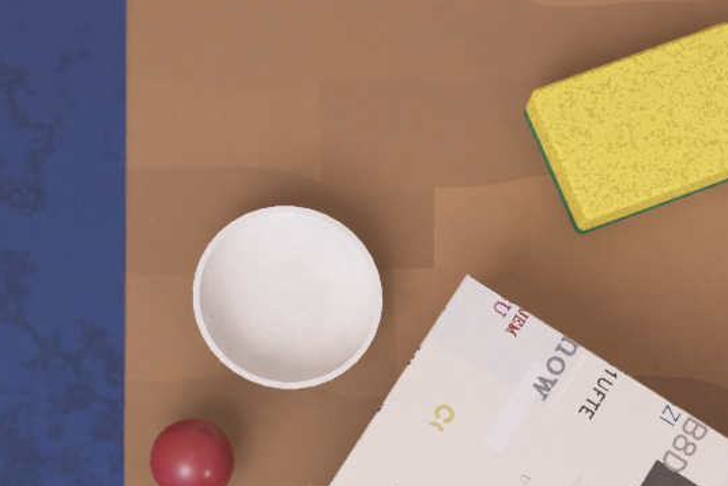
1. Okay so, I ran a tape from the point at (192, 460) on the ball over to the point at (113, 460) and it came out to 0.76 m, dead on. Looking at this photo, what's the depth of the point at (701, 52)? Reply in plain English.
The depth is 1.19 m.
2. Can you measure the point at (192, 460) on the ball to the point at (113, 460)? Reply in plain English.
Straight line: 0.76 m.
